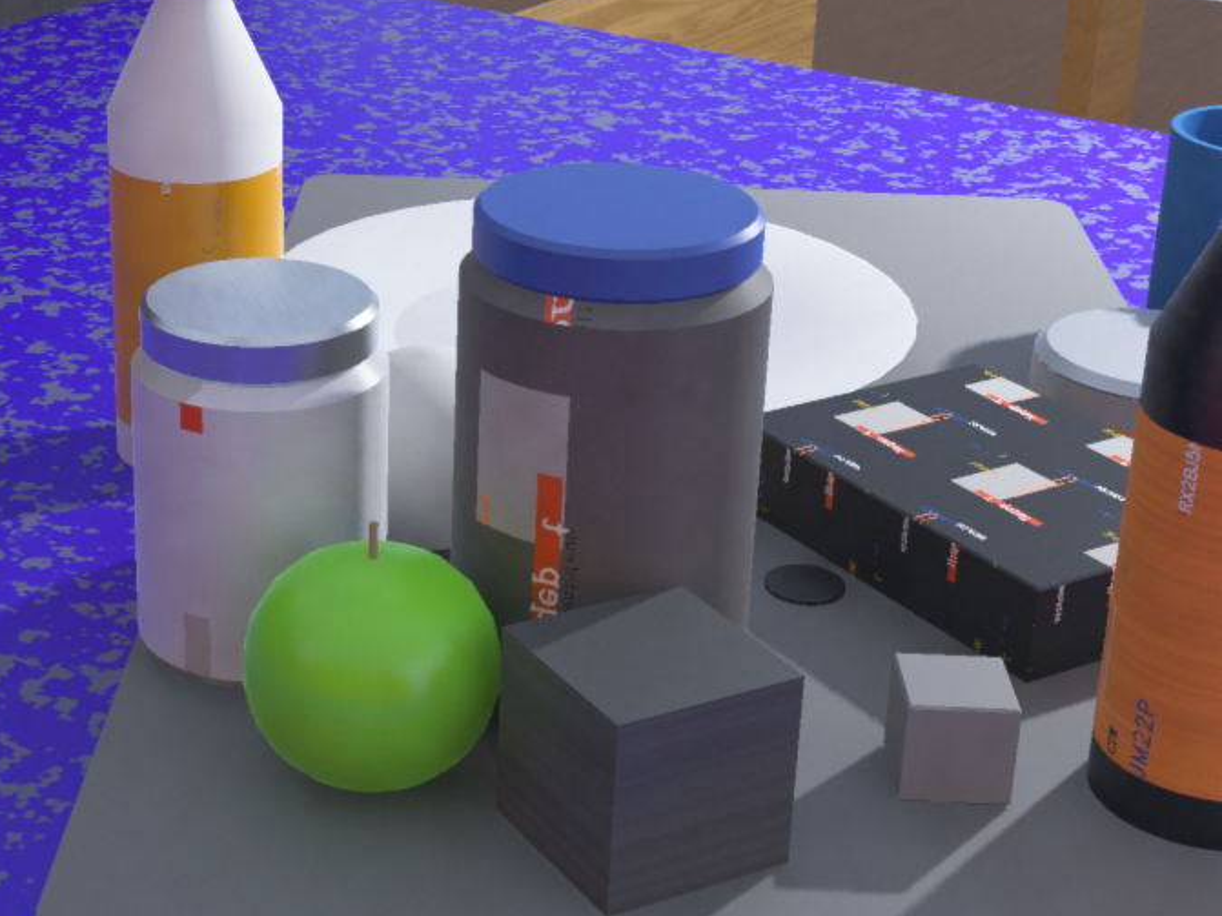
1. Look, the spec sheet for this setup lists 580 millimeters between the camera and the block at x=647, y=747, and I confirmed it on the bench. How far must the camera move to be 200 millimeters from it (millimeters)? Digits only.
380
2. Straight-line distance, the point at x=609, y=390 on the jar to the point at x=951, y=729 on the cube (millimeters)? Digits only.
129
